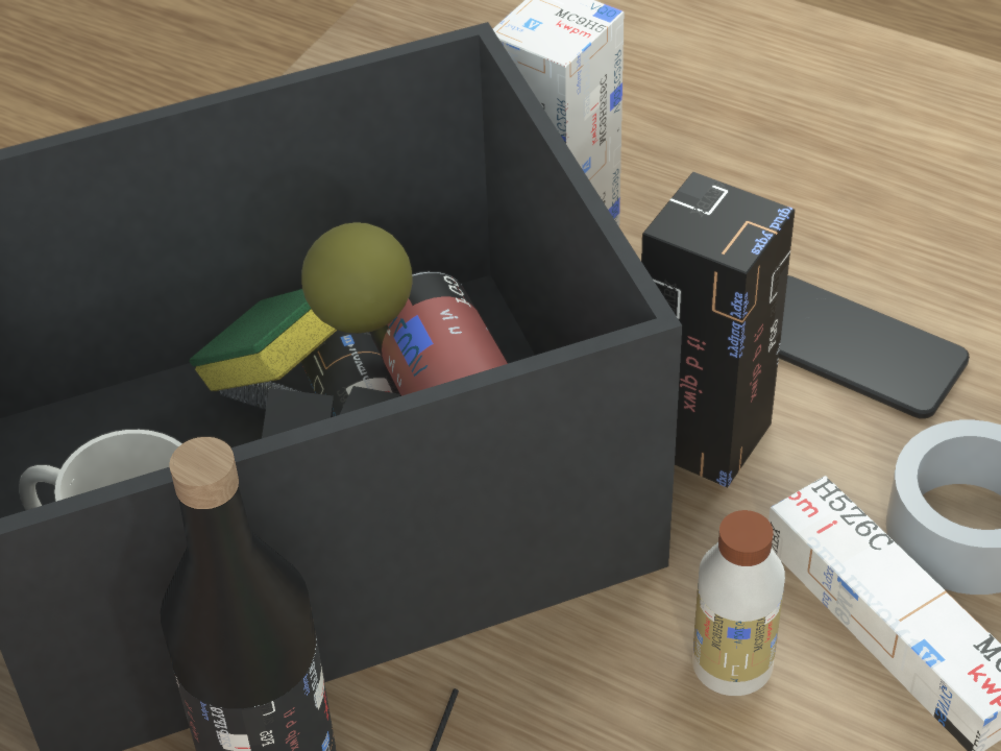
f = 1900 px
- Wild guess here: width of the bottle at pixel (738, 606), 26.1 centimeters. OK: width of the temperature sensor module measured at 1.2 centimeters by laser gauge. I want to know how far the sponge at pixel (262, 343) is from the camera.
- I'd estimate 117.1 centimeters.
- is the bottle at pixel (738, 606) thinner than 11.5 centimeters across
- yes
